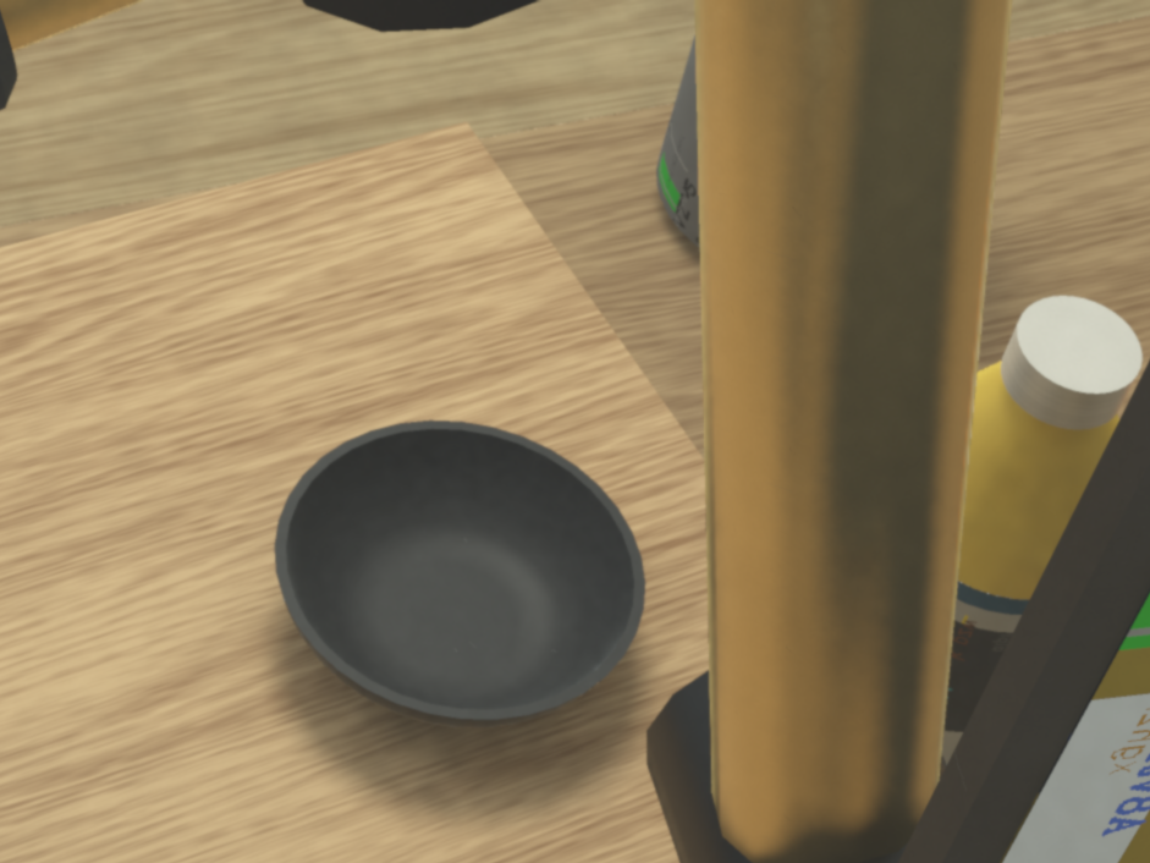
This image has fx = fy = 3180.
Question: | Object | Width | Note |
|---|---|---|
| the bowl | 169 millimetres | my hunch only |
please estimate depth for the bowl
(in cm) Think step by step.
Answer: Actual size ≈ 9.6 cm
Edge pixels: (276, 574), (643, 574)
Apparent size = 643 − 276 = 367 px
Distance from the camera = focal length × actual size ÷ apparent size = 3180 × 9.6 ÷ 367 = 83.2 cm
